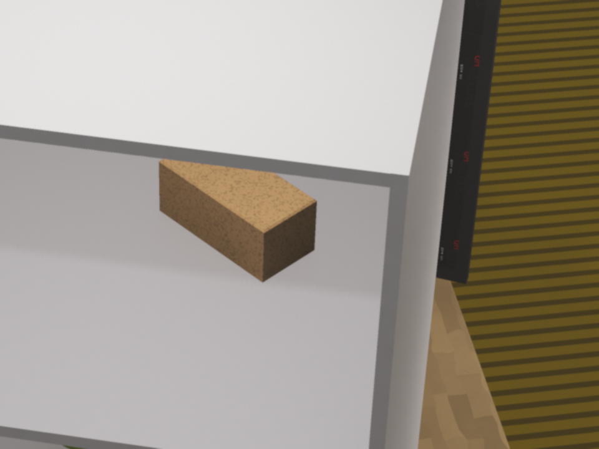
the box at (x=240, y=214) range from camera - 744 mm
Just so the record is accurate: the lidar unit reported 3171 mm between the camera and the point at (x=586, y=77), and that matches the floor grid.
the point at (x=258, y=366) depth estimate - 676 mm
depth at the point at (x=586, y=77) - 3171 mm
